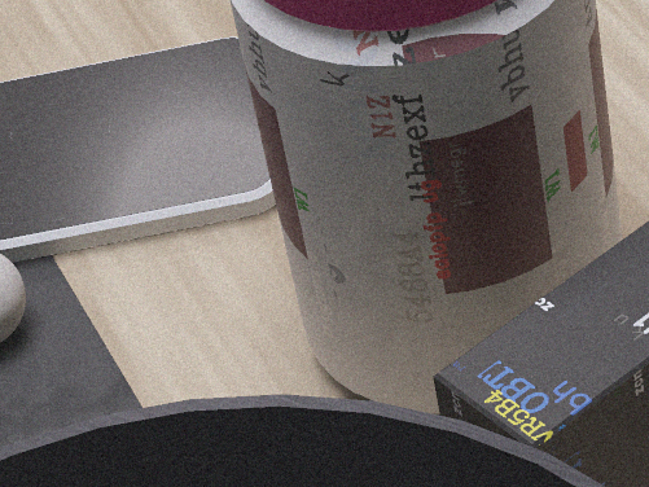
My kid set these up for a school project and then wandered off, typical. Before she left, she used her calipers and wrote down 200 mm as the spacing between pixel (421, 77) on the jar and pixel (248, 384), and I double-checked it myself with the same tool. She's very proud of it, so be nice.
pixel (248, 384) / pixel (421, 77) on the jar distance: 200 mm
